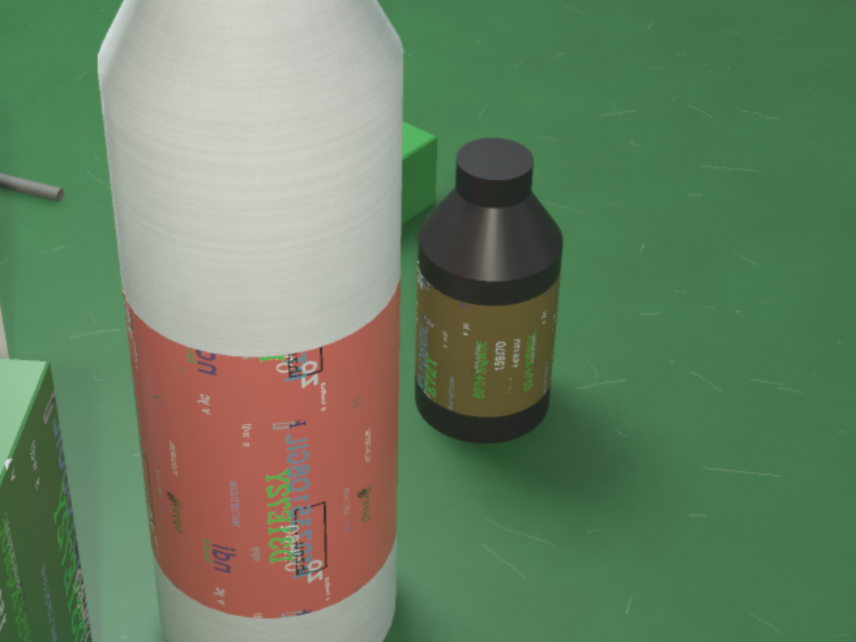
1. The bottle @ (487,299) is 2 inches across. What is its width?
2 inches
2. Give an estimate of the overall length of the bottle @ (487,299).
4.6 inches
